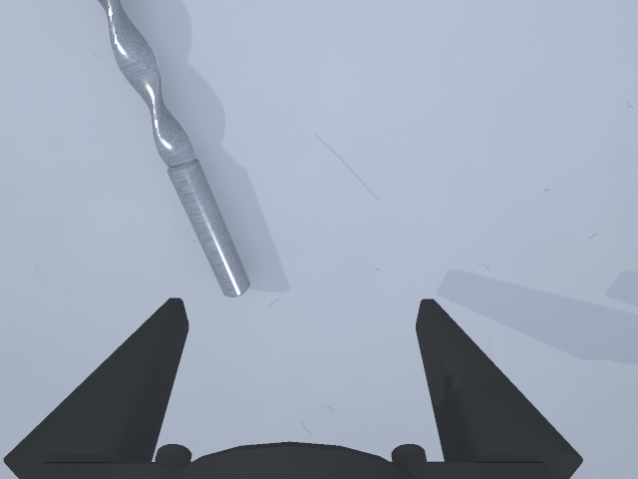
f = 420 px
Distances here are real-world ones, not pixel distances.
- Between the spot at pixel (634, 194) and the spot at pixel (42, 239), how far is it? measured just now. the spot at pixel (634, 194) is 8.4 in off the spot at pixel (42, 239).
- A string stretched from the spot at pixel (42, 239) to the spot at pixel (634, 194) would measure 8.4 in.
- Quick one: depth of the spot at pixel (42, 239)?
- Seen from the camera, the spot at pixel (42, 239) lies at a depth of 6.2 in.
